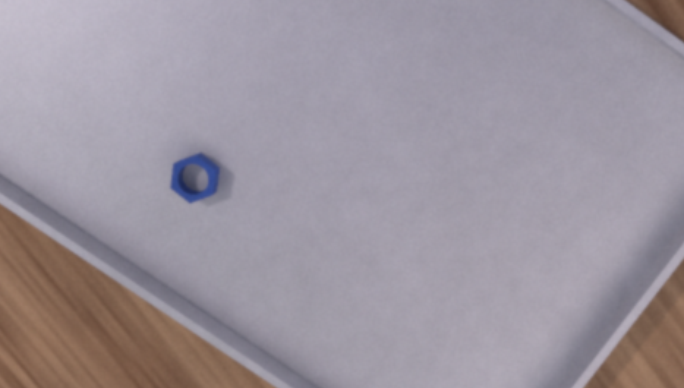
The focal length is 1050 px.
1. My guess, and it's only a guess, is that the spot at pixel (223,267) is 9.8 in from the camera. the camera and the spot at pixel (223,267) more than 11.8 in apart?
no
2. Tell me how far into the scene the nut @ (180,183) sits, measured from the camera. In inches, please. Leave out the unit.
9.3
